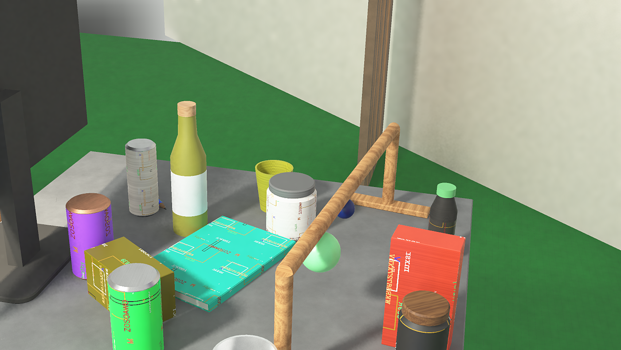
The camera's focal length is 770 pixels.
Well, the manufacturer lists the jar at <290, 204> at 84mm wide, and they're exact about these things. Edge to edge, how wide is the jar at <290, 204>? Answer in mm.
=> 84mm.
